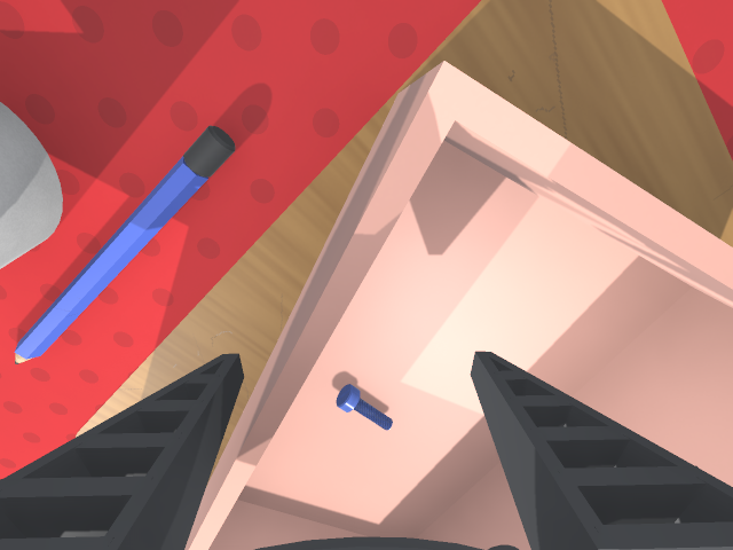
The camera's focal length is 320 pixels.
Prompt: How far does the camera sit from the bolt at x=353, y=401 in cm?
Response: 14.4 cm.

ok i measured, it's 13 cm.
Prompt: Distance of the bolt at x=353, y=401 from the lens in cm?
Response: 13 cm.

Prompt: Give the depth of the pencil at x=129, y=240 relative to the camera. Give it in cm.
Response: 10.4 cm.

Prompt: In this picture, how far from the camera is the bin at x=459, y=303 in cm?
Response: 12 cm.

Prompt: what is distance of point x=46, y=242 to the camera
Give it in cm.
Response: 11.3 cm.

